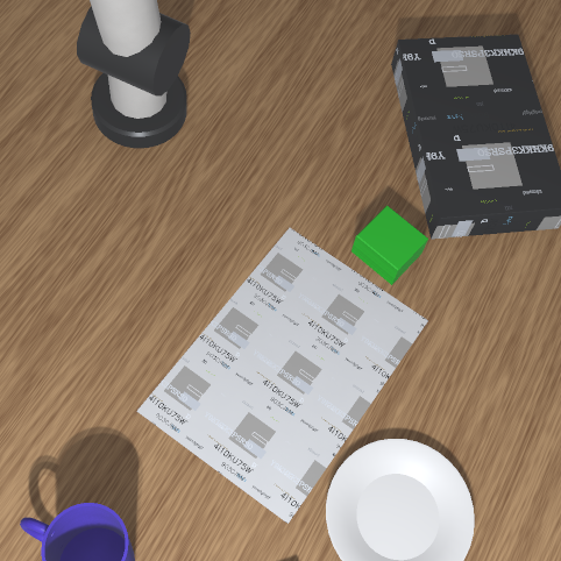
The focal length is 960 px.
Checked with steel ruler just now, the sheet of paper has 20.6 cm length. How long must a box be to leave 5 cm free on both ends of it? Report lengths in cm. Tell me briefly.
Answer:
That comes to 30.6 cm.
